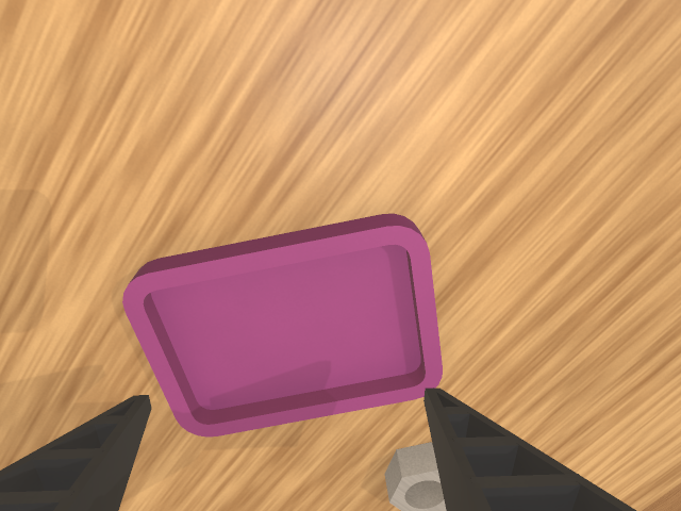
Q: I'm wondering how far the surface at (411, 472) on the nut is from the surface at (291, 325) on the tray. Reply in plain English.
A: Straight-line distance, the surface at (291, 325) on the tray to the surface at (411, 472) on the nut: 3.1 inches.
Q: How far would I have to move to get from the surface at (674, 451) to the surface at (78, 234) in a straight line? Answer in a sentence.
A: The direct distance between the surface at (674, 451) and the surface at (78, 234) works out to 9.9 inches.
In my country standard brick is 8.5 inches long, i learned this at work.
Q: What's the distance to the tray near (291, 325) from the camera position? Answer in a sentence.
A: The tray near (291, 325) sits 6.1 inches from the camera.
